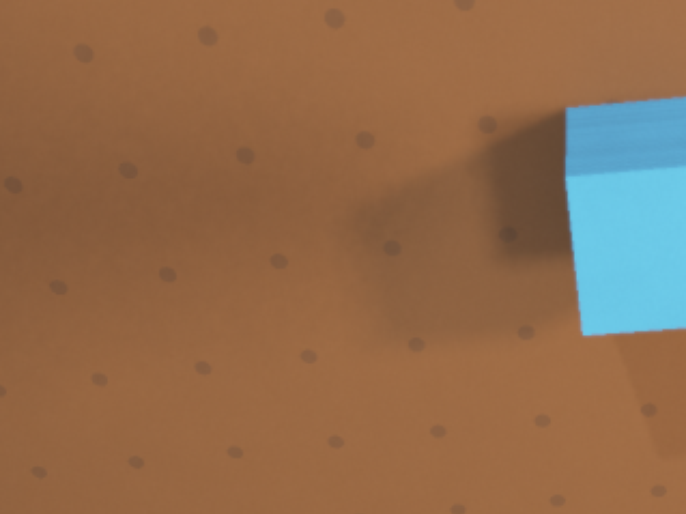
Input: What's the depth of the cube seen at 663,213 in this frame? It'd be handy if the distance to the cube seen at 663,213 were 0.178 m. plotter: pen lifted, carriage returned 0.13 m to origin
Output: about 0.222 m
